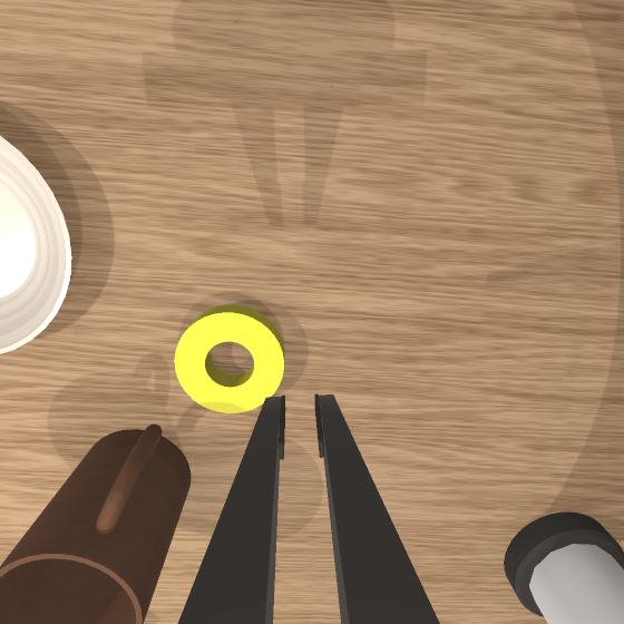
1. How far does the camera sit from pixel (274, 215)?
It's 27.5 cm away.
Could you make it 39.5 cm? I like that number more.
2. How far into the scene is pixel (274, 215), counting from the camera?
Looks like 27.5 cm.
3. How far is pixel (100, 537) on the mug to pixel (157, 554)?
About 3.9 cm.
